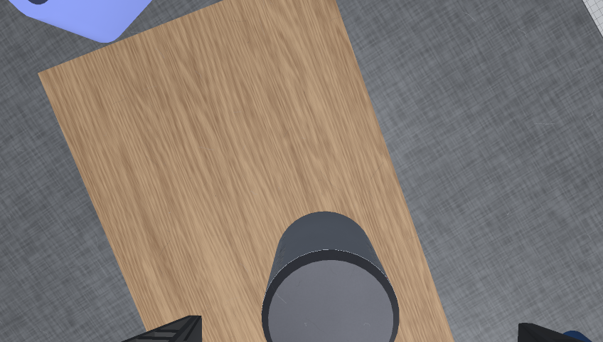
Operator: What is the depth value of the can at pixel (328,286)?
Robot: approximately 9.3 in
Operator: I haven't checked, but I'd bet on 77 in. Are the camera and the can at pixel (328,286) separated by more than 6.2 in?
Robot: yep
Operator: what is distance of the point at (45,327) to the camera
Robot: approximately 14.2 in
